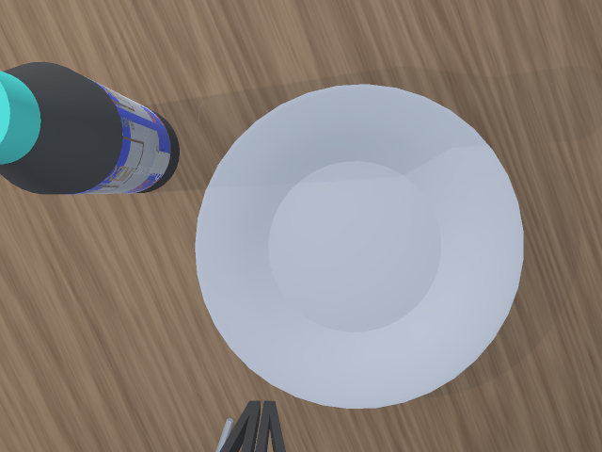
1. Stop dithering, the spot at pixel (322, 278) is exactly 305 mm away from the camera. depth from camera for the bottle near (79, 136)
The range from the camera to the bottle near (79, 136) is 184 mm.
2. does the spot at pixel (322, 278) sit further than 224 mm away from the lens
yes
